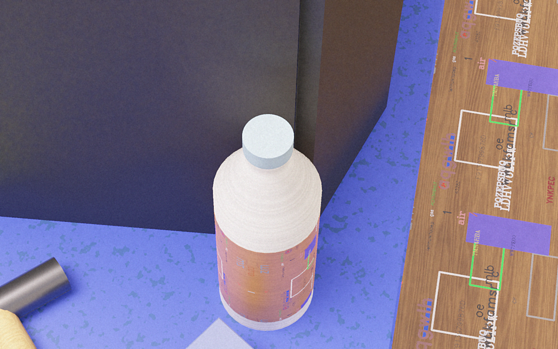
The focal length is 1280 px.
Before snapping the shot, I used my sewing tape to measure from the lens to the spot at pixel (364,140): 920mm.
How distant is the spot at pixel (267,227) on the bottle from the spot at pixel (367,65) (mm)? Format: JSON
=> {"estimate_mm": 146}
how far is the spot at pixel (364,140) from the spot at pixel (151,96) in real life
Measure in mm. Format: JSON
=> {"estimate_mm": 224}
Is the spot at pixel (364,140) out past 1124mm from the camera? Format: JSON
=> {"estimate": false}
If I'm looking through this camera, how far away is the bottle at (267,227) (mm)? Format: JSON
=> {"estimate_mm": 731}
